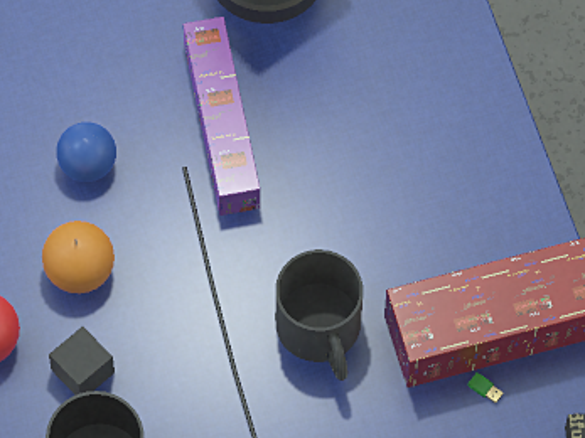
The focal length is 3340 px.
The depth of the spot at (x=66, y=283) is 3.16 m.
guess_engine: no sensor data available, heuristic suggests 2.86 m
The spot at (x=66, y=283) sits 3.16 m from the camera.
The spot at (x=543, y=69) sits 4.17 m from the camera.
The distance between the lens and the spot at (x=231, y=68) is 3.24 m.
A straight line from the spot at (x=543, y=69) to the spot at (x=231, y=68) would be 1 m long.
